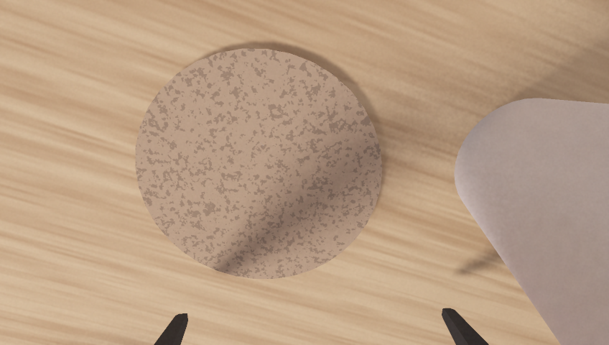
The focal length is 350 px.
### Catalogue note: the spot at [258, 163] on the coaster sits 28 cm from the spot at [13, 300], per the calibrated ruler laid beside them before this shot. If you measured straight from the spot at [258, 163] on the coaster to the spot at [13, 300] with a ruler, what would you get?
28 cm

